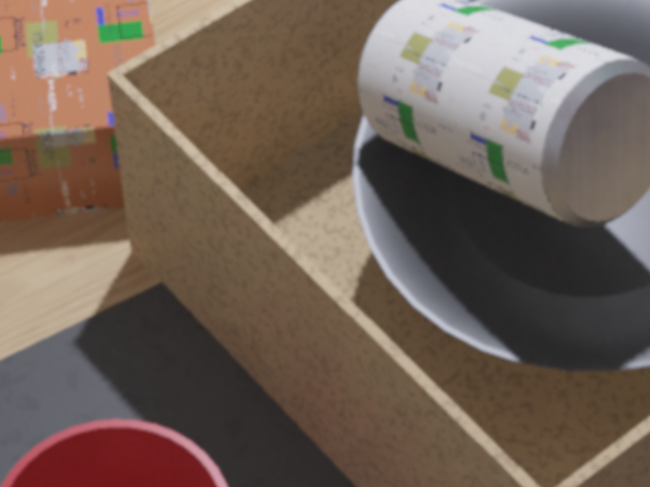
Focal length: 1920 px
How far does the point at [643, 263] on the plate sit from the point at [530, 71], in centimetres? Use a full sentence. The direct distance between the point at [643, 263] on the plate and the point at [530, 71] works out to 11.4 centimetres.
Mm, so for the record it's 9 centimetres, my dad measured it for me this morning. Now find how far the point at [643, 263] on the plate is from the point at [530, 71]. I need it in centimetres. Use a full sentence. As the crow flies, the point at [643, 263] on the plate to the point at [530, 71] is 9 centimetres.
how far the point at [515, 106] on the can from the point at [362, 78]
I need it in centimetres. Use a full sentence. A string stretched from the point at [515, 106] on the can to the point at [362, 78] would measure 7.2 centimetres.
